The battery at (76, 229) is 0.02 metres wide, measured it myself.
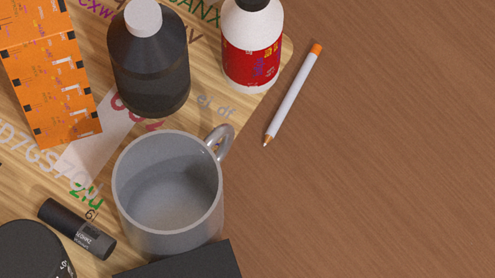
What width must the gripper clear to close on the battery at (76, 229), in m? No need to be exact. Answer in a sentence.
You said it's 0.02 metres.
